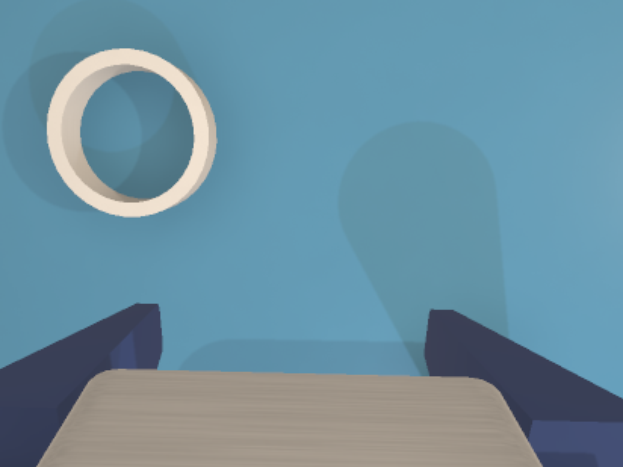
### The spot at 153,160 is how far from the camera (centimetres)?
30.7

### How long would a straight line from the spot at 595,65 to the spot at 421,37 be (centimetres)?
9.9

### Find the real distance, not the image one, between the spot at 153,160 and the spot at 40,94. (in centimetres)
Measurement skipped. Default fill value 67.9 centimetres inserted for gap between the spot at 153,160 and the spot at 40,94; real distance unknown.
7.9

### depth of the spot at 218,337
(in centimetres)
32.5

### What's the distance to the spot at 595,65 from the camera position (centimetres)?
29.9

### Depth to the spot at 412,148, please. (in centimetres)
30.6

